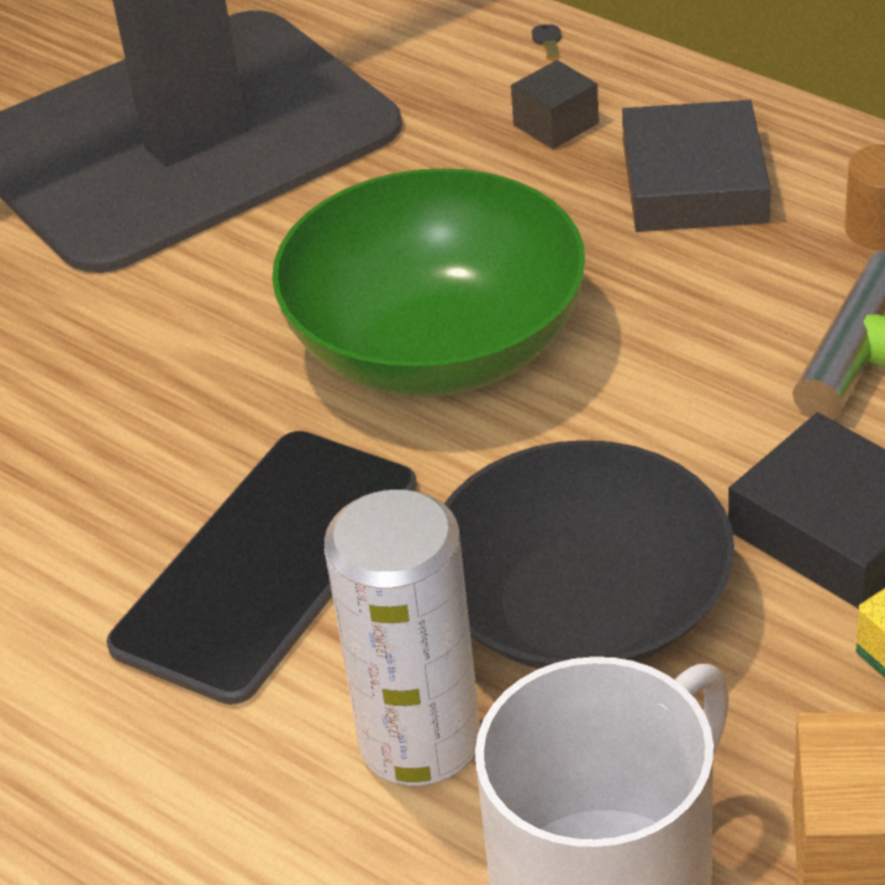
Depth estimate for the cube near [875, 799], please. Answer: 84 cm, roughly.
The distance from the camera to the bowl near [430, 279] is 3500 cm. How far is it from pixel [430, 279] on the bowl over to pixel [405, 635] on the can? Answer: Estimated: 35 cm.
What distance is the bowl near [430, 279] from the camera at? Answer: 3500 cm can't be right. It looks like about 116 cm.
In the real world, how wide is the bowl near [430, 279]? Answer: It's about 16 cm across.
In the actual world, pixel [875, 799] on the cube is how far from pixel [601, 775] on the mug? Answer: It comes to 12 cm.
